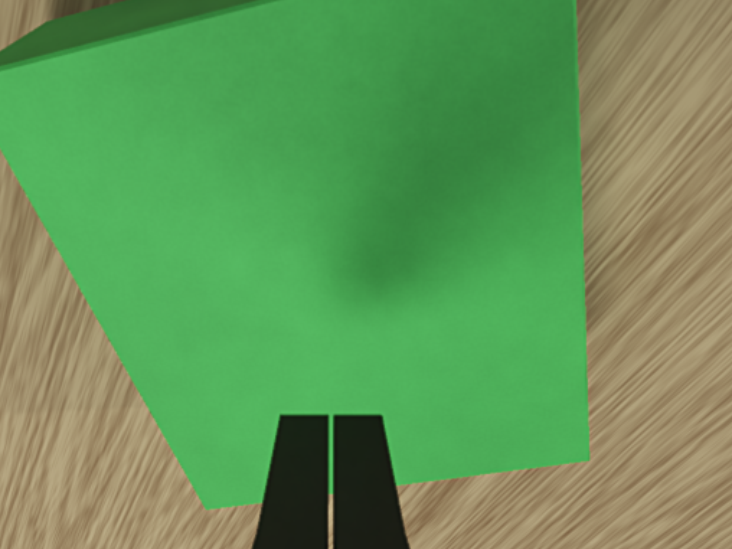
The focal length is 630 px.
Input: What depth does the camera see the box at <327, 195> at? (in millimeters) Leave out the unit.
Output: 137
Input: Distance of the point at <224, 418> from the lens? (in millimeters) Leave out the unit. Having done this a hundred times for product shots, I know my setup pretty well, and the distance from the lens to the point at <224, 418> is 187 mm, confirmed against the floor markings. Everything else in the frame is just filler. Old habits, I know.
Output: 187
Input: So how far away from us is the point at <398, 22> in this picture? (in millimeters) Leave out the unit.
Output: 122
